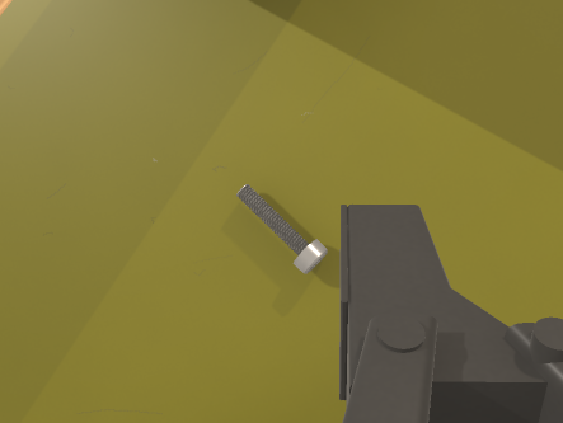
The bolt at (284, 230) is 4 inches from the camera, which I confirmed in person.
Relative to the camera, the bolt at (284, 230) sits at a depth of 4 inches.
